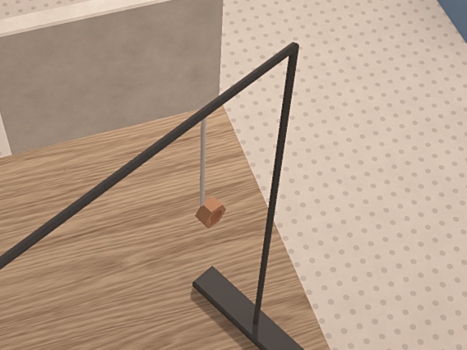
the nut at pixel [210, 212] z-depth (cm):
61.2
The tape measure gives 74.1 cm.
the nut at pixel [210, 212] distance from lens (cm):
74.1
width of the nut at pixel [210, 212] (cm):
2.3
